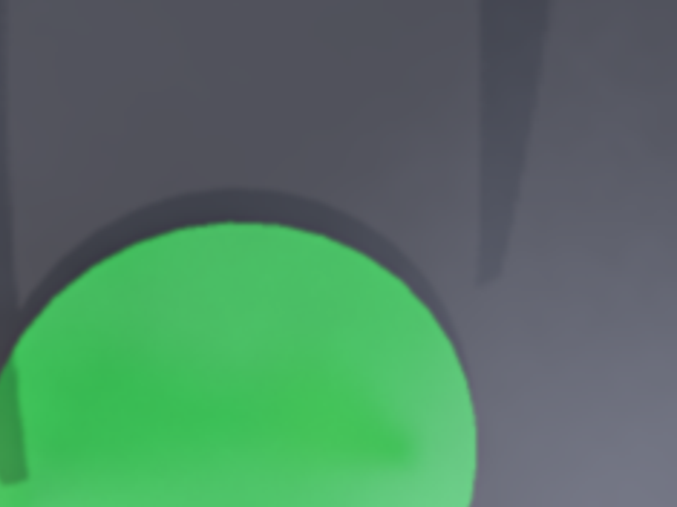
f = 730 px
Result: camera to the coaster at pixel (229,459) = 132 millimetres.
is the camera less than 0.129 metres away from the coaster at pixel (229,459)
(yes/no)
No
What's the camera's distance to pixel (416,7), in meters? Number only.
0.144
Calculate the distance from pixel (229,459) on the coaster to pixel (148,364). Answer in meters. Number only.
0.024
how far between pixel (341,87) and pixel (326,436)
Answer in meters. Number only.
0.067
